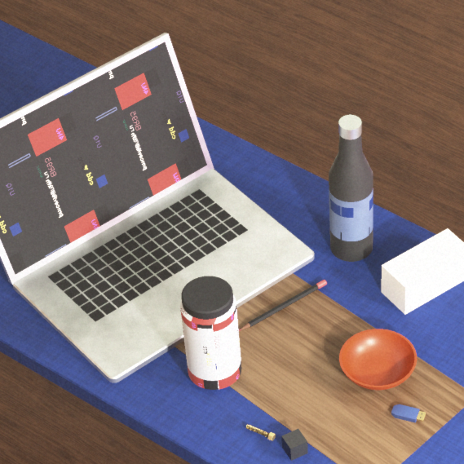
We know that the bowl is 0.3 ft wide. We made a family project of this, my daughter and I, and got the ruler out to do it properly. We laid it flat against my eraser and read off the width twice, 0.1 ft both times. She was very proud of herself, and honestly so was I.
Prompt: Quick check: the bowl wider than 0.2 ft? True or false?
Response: true

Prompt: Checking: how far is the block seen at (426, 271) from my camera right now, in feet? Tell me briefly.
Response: 7 ft from the camera.

